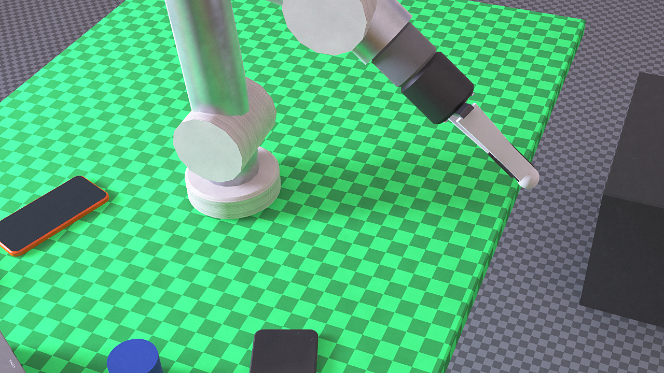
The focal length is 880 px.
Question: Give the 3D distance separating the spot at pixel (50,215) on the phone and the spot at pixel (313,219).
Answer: Roughly 32.8 cm

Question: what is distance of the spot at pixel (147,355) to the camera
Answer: Roughly 87.5 cm

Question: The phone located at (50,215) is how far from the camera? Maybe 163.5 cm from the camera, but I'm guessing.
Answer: Roughly 109.3 cm

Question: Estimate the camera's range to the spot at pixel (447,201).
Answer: Roughly 109.8 cm

